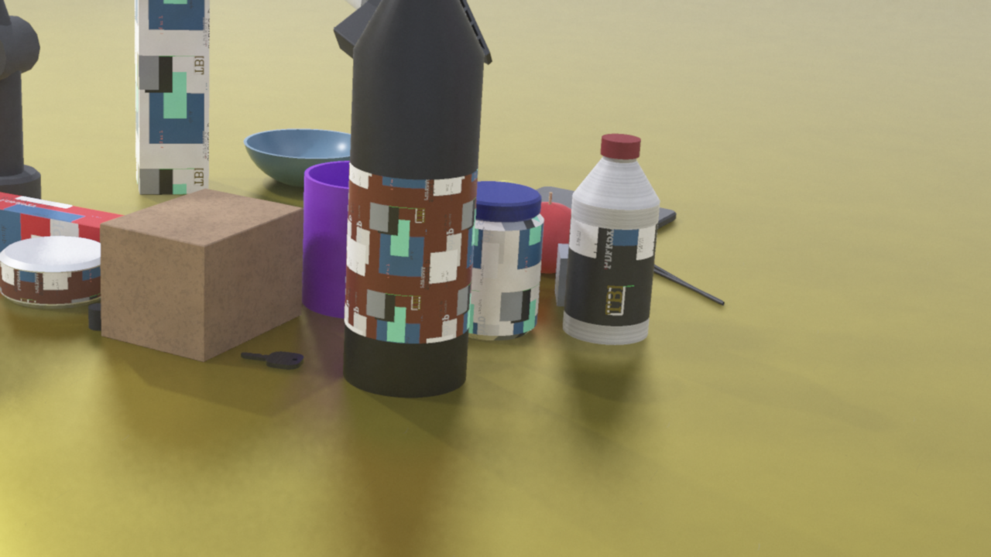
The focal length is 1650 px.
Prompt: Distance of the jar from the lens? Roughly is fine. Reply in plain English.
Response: The range from the camera to the jar is 123 cm.

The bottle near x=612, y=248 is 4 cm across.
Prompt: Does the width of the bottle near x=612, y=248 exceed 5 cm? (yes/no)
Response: No

